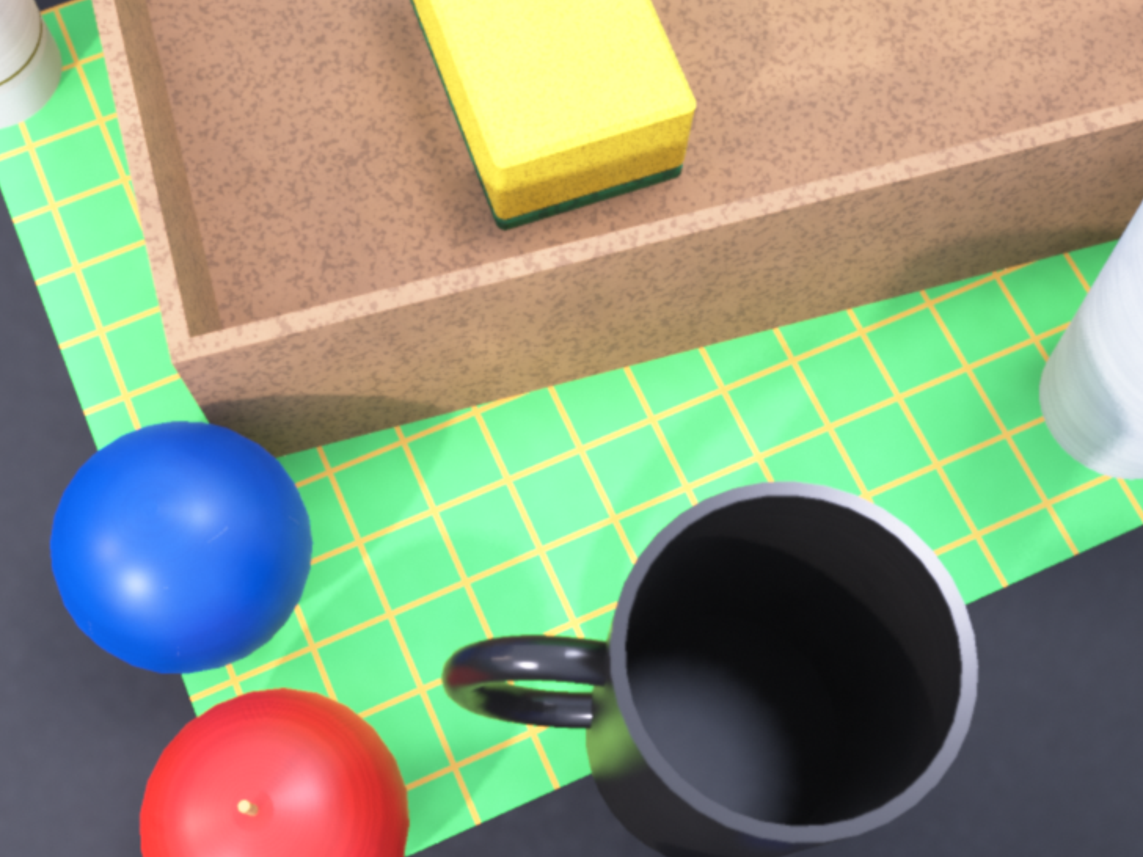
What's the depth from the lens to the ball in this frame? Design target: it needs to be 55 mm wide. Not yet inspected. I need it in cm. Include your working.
Actual size ≈ 6.4 cm
Edge pixels: (51, 547), (311, 547)
Size in the image = 311 - 51 = 260 px
Focal length ≈ 1310 px
Depth = focal length * actual size / size in the image = 1310 * 6.4 / 260 = 32.2 cm
